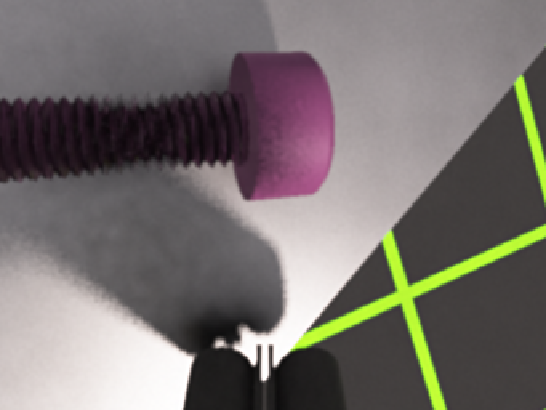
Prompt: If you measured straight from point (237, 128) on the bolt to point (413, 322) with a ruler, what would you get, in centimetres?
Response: 7.6 centimetres

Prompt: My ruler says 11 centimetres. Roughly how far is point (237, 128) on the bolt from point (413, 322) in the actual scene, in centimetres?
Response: 11 centimetres

